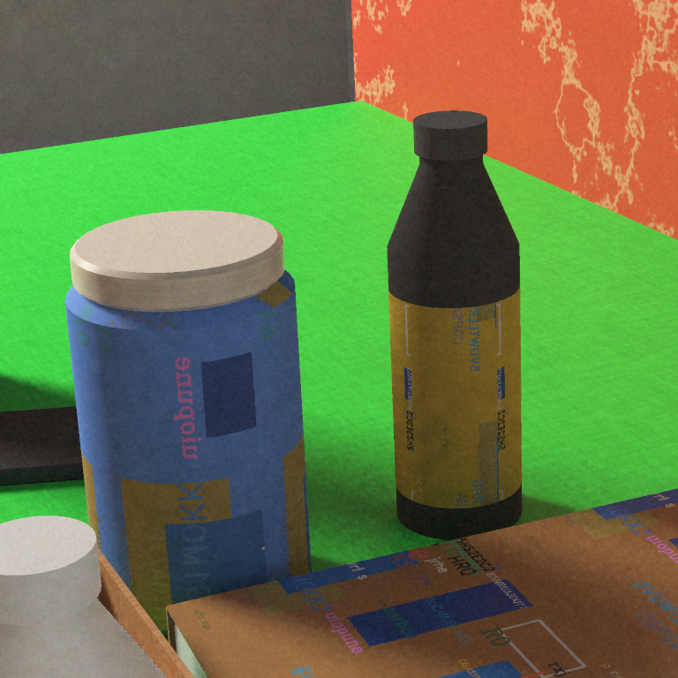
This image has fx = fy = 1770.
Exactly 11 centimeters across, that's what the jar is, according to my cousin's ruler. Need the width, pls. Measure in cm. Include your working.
Physical span = 11.0 cm (given)
So the width is 11.0 cm.
